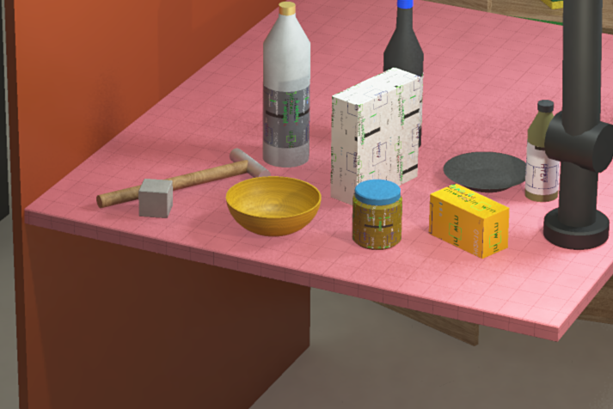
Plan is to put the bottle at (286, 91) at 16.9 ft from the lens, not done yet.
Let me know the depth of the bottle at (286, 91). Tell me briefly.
The depth of the bottle at (286, 91) is 18.4 ft.
